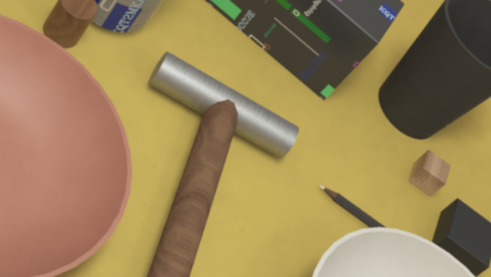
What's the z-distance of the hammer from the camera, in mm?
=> 693 mm
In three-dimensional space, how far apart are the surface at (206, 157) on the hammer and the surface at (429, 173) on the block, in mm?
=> 206 mm
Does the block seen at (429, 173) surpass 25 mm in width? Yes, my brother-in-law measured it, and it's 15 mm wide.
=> no
